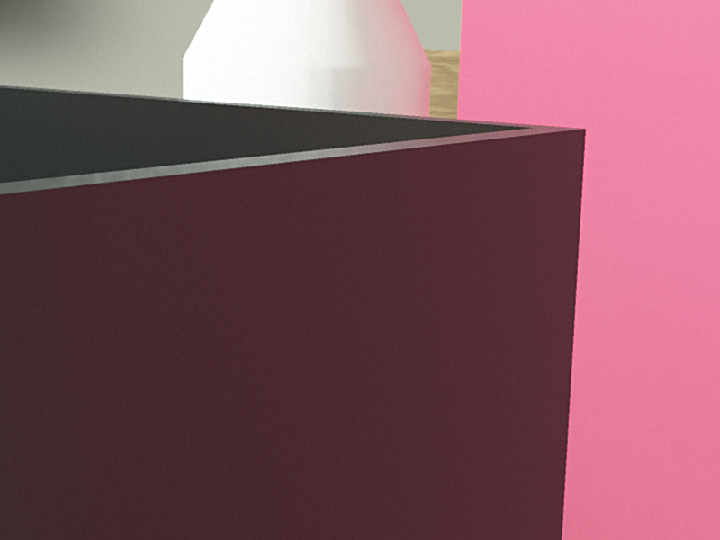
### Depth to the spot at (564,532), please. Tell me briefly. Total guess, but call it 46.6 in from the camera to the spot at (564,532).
Looks like 32.9 in.

